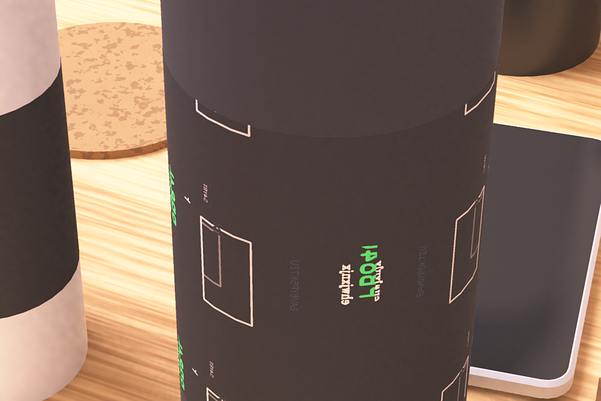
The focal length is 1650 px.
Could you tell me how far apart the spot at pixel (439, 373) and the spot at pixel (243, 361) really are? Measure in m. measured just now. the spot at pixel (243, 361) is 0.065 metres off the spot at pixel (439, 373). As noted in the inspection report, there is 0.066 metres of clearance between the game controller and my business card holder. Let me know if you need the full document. 0.065
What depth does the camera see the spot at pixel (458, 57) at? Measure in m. 0.459
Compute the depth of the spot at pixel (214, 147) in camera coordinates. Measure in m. 0.477
